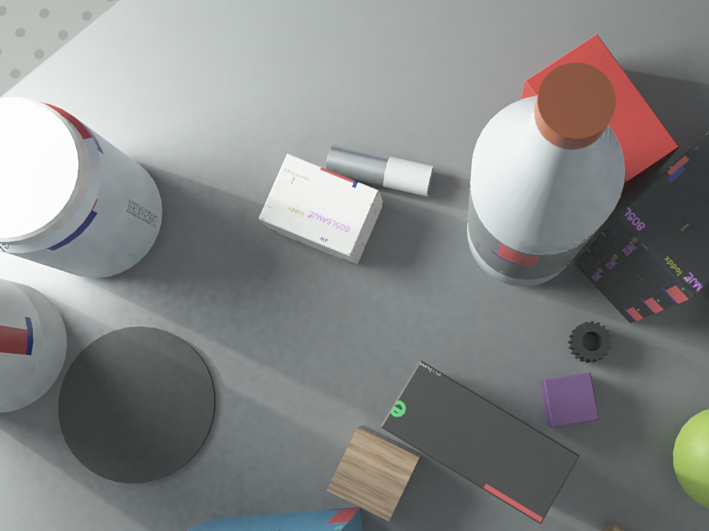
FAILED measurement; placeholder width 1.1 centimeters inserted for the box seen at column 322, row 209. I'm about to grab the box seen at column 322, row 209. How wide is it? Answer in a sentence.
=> That'd be about 6.9 centimeters.
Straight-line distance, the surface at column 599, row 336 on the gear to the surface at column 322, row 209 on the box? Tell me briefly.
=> roughly 19.8 centimeters
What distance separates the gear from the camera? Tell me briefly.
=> Roughly 64.7 centimeters from the viewpoint.
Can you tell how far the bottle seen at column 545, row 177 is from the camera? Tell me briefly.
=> Approximately 43.8 centimeters.
